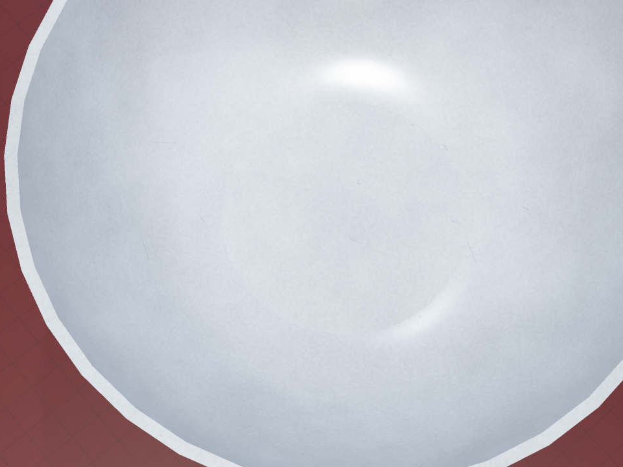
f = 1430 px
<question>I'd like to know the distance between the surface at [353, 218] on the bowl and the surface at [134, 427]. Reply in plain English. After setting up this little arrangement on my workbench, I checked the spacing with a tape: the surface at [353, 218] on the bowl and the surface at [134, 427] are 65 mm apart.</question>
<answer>Straight-line distance, the surface at [353, 218] on the bowl to the surface at [134, 427]: 65 mm.</answer>
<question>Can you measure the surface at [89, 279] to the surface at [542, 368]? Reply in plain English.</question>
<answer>Going straight from the surface at [89, 279] to the surface at [542, 368] covers 91 mm.</answer>
